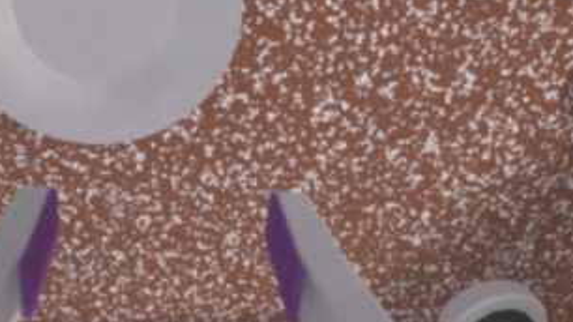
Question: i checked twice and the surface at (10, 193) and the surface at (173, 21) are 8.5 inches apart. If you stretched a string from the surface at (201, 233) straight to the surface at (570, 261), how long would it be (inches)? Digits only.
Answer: 15.1

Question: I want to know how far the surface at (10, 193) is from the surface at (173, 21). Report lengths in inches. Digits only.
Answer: 8.5

